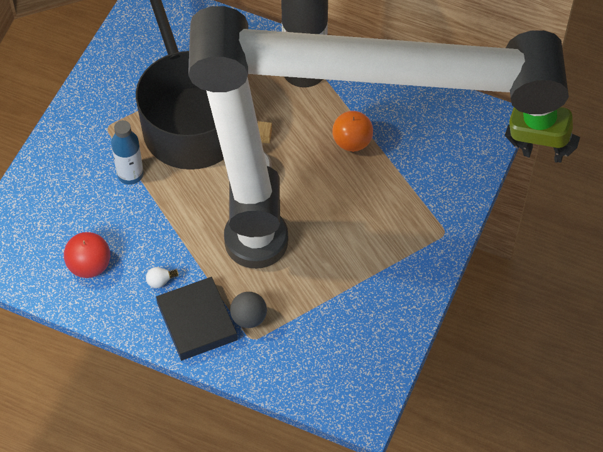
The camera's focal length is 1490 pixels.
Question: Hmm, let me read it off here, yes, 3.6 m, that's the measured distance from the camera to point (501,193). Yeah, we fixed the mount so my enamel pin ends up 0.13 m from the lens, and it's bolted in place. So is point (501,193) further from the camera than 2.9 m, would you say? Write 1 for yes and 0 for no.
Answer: 1

